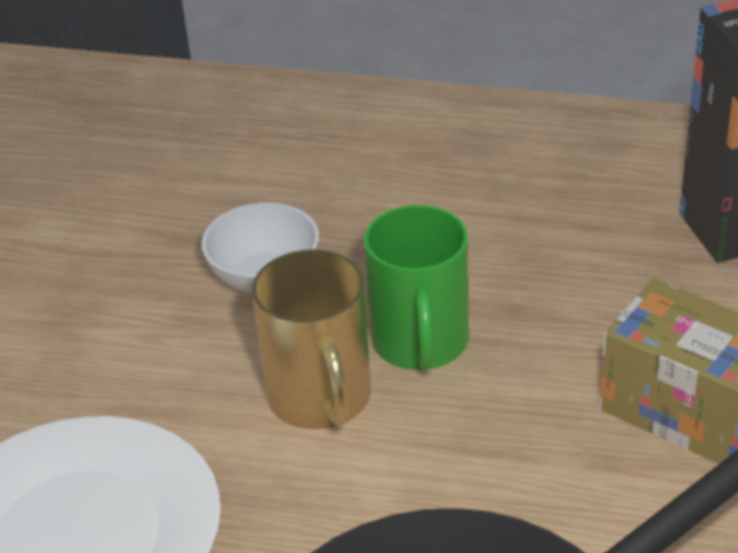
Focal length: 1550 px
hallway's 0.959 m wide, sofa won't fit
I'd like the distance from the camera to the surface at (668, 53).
3.157 m.
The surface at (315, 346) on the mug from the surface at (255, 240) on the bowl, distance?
0.221 m.
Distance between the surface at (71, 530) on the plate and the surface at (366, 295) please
0.302 m.
